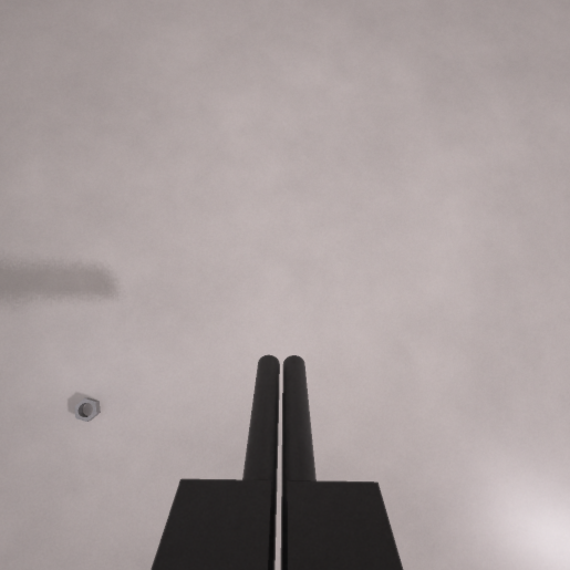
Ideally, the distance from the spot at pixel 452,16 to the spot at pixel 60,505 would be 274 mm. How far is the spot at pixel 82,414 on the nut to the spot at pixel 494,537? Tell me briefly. Just about 216 mm.
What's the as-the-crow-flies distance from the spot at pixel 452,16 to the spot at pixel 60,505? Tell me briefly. 382 mm or so.
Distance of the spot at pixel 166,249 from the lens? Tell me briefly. I'd estimate 202 mm.
